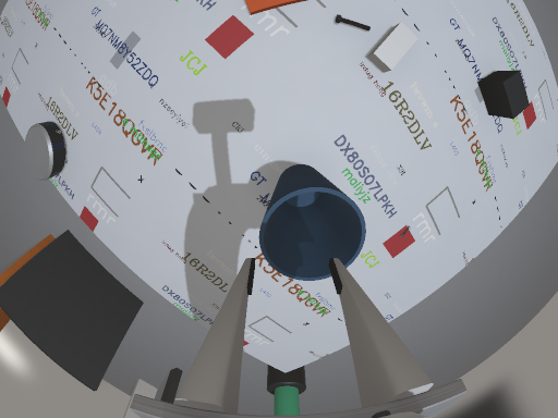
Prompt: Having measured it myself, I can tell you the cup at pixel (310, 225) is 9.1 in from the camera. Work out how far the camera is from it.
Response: 9.1 in

